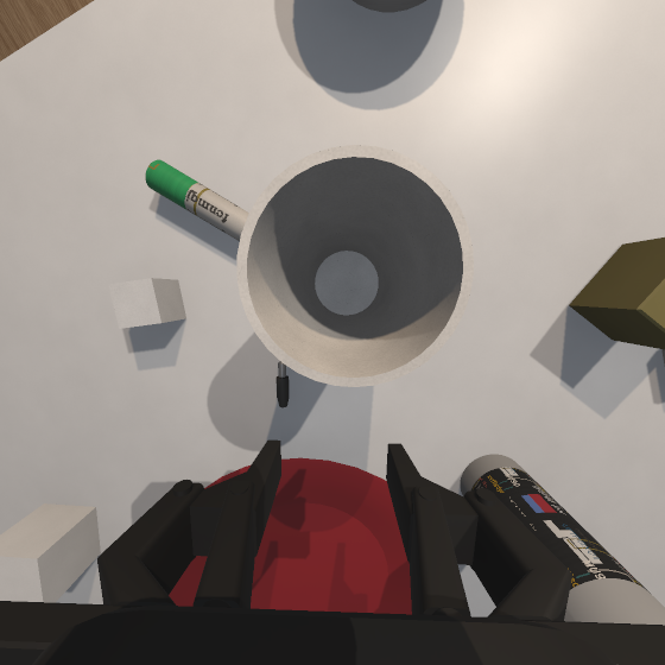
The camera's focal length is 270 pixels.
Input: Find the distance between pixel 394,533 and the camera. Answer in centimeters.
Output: Around 19.9 cm
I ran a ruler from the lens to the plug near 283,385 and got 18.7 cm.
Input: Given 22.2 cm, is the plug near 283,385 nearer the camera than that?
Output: Yes
